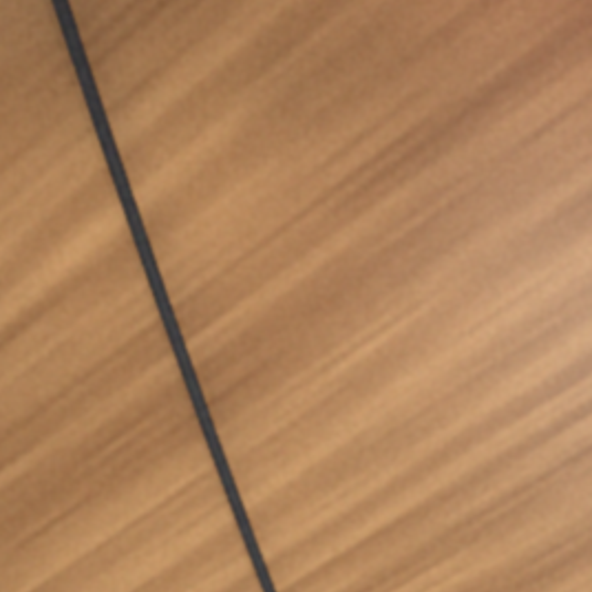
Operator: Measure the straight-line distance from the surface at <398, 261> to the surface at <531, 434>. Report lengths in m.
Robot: 0.053 m
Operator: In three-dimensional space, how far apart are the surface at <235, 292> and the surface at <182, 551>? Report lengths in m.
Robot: 0.071 m
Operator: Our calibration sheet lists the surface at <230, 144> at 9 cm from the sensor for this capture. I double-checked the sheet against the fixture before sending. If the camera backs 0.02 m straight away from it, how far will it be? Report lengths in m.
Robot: 0.11 m
